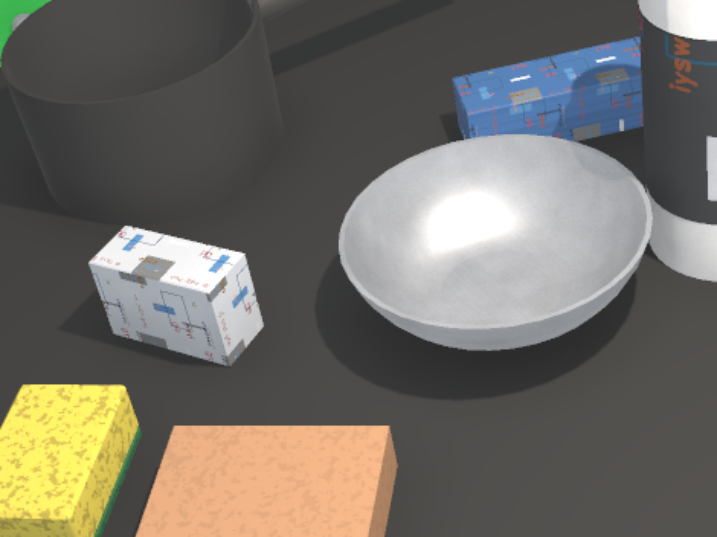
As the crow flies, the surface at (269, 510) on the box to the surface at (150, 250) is 0.197 m.
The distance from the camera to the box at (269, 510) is 0.697 m.
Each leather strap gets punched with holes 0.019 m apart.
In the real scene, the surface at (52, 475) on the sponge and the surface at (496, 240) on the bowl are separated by 0.297 m, point to point.
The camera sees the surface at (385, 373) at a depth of 0.803 m.
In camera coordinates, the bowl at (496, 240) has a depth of 0.869 m.
